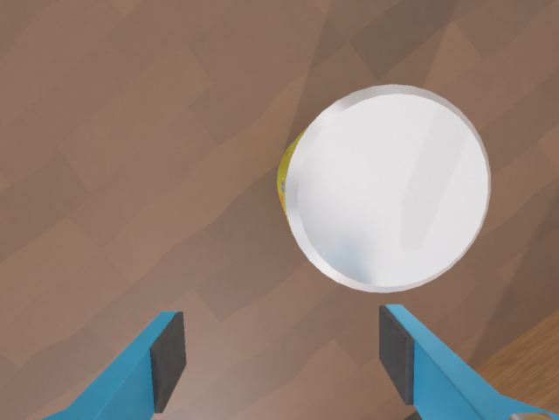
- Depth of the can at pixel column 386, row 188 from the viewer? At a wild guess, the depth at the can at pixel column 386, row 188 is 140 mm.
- 103 mm
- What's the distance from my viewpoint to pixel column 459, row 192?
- 104 mm
